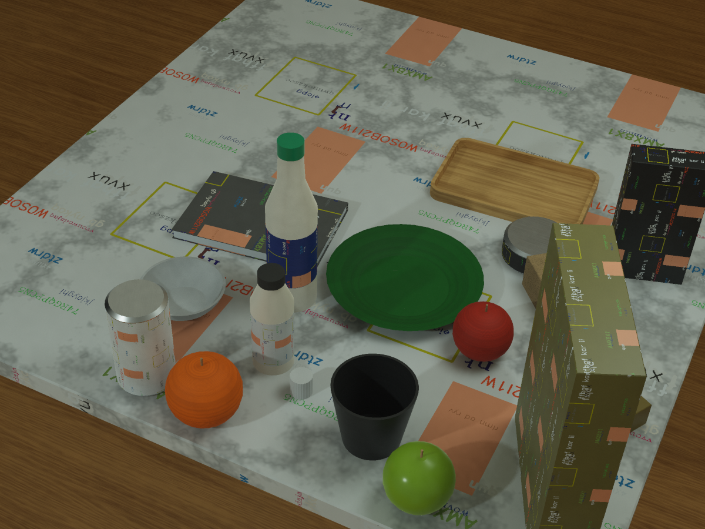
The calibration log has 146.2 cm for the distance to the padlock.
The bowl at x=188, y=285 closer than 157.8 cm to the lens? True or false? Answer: true
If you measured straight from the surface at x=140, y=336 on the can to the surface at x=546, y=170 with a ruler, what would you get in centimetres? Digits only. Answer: 66.3
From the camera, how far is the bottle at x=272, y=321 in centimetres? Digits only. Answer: 119.9
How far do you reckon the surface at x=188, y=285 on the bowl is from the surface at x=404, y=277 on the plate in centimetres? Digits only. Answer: 26.6
